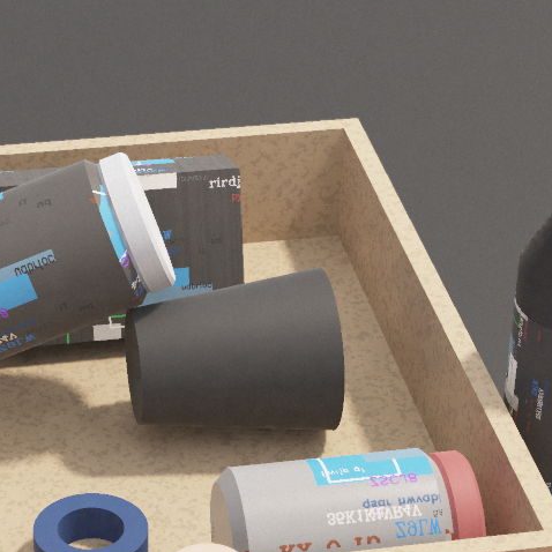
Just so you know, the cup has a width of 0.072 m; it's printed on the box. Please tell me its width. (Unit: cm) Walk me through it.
Real size = 7.2 cm, as given
There's nothing to calculate: the width is 7.2 cm.
